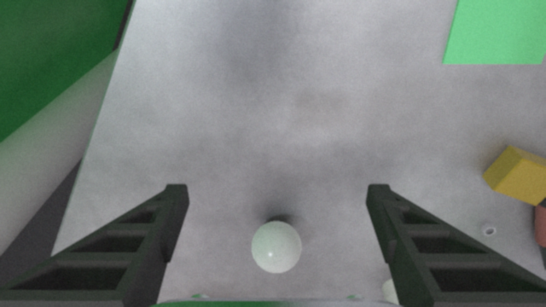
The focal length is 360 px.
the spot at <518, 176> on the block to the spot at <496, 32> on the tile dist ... 0.102 m
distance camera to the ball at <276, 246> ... 0.272 m
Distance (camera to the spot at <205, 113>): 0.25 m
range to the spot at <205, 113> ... 0.25 m
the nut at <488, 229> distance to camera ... 0.305 m
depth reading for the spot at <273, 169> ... 0.275 m
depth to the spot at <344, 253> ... 0.325 m
